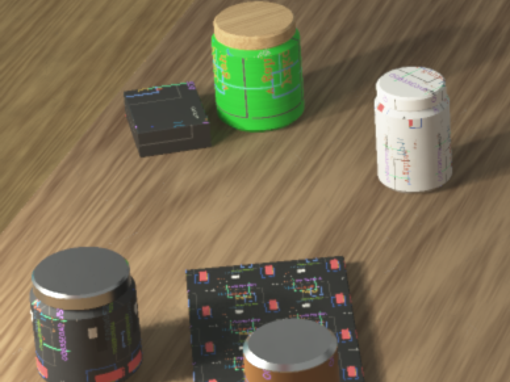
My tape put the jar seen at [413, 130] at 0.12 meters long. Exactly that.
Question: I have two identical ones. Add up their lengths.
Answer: 0.24 meters

